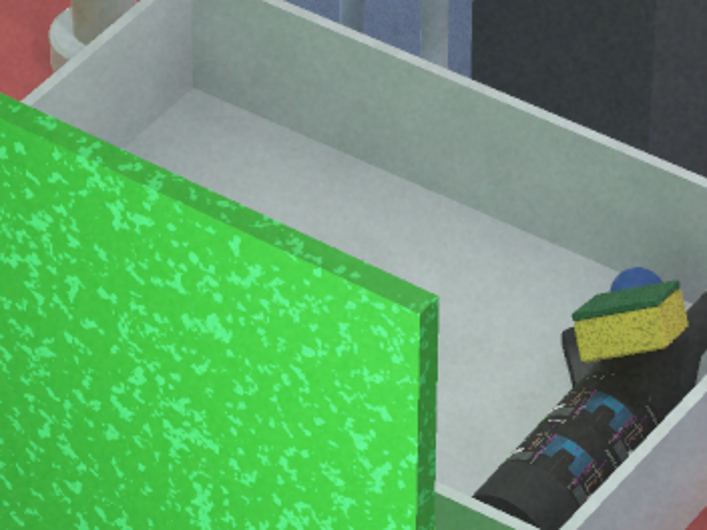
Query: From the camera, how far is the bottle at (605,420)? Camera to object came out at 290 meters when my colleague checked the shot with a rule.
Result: 290 meters can't be right. It looks like about 3.46 meters.
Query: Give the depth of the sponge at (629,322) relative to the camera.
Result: 3.44 meters.
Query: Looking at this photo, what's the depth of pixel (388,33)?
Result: 5.32 meters.
